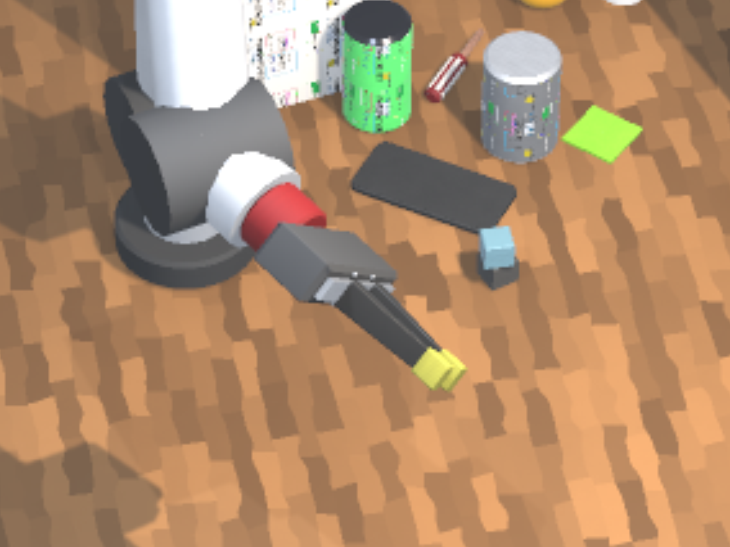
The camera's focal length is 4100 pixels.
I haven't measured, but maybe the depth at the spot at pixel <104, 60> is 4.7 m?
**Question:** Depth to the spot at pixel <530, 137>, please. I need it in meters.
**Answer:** 3.9

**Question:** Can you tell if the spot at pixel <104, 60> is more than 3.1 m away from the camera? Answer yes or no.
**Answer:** yes

